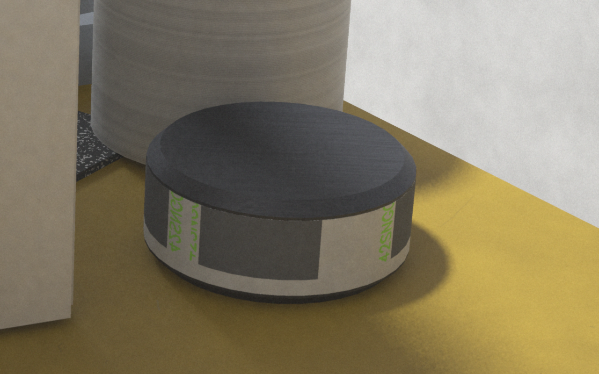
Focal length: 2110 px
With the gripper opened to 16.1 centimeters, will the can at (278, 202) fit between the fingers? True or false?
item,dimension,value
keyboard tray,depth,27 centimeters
True
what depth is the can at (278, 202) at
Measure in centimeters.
62.8 centimeters
